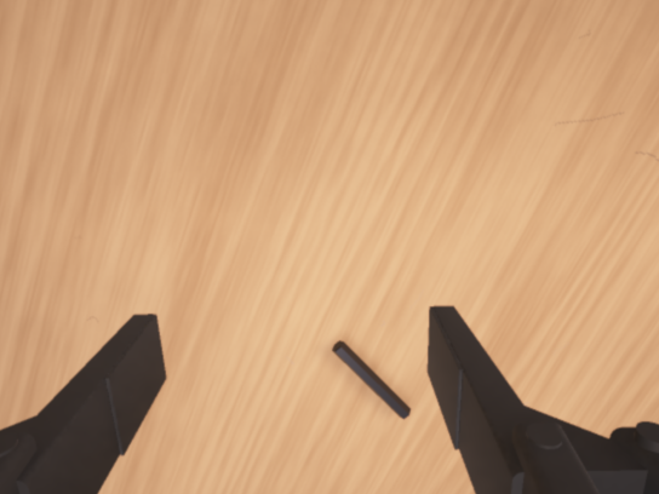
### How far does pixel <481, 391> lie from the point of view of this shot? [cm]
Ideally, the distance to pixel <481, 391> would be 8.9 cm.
8.1

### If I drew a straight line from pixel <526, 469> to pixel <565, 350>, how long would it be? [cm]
16

